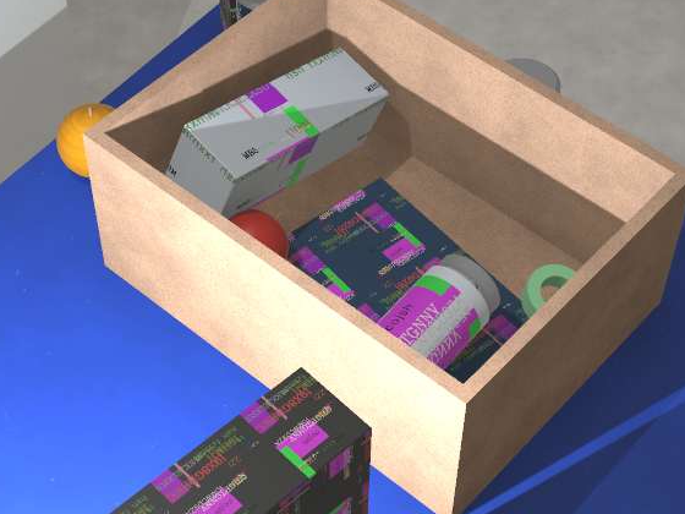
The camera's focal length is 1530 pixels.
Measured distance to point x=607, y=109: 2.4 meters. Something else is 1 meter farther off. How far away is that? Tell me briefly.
Going by the figure you gave, it's 3.4 meters.
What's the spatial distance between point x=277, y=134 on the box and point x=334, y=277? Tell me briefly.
0.14 meters
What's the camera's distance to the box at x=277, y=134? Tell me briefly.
That's 1.31 meters.
